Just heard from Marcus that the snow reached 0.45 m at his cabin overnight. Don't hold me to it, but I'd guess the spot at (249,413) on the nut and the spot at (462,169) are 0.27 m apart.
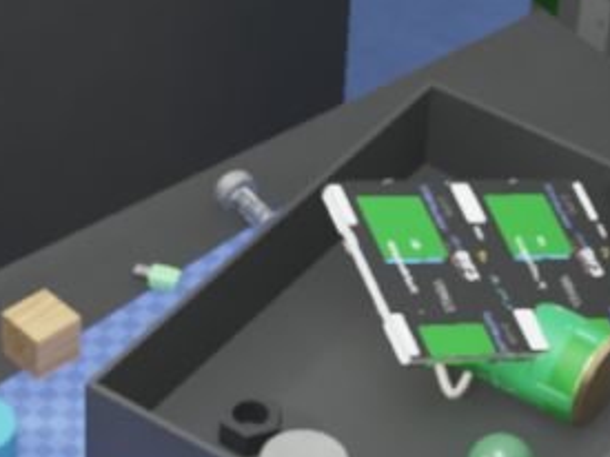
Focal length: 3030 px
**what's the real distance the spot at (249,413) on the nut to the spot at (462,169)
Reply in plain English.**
About 0.3 m apart.

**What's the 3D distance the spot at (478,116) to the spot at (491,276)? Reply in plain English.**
0.2 m or so.

